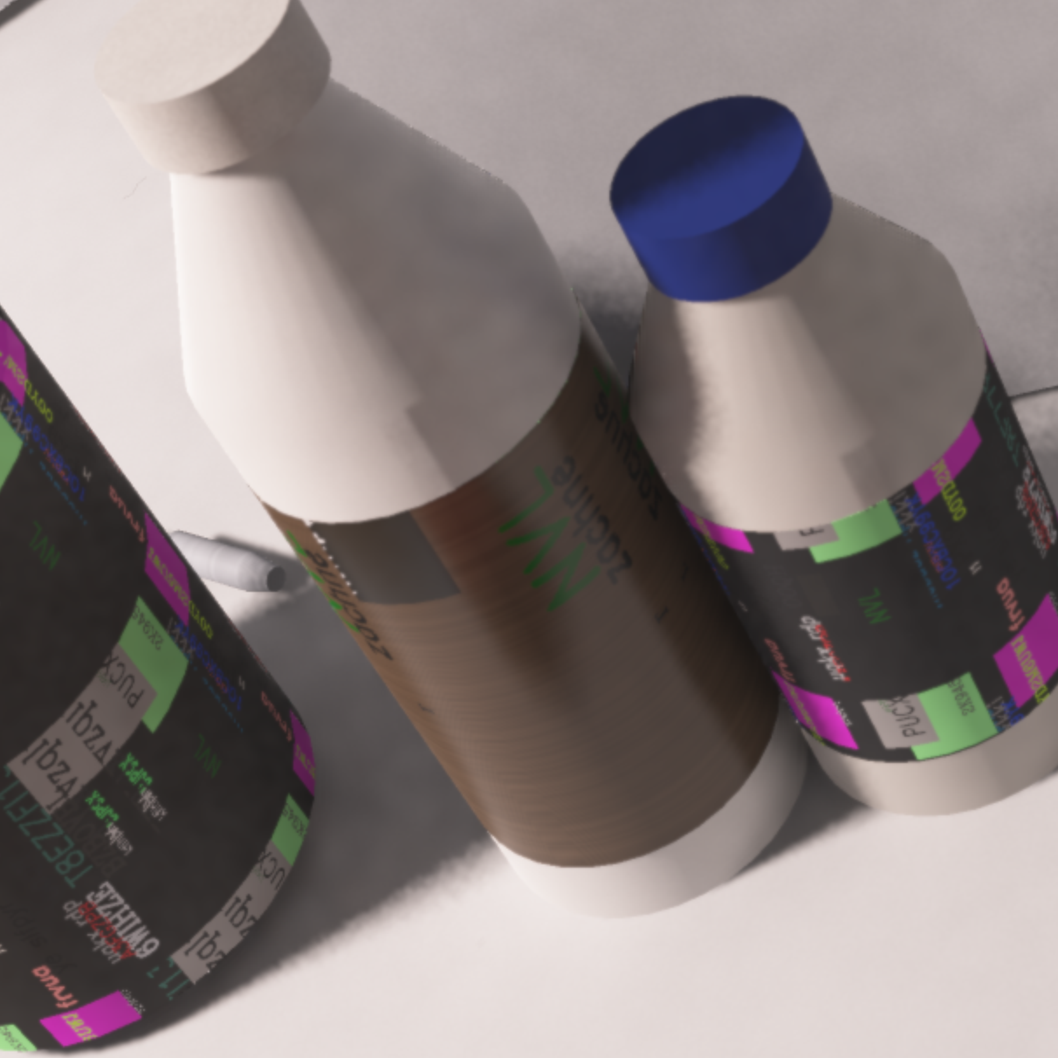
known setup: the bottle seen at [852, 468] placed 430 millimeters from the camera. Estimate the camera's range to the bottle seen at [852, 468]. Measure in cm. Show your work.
Distance ≈ 43.0 cm (from the question)
No estimate is needed, so the answer is 43.0 cm.
